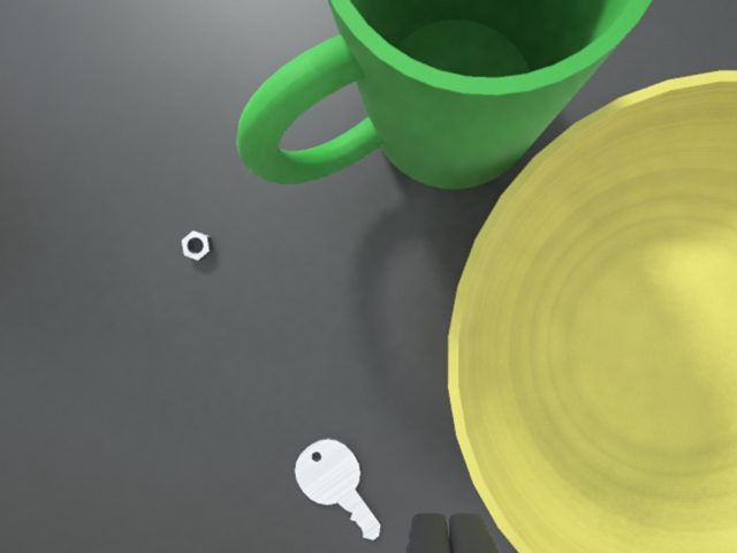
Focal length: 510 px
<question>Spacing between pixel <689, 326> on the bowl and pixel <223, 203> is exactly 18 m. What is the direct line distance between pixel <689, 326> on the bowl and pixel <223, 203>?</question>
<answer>Roughly 18.2 centimeters. The 18 m figure must have the wrong number or unit.</answer>
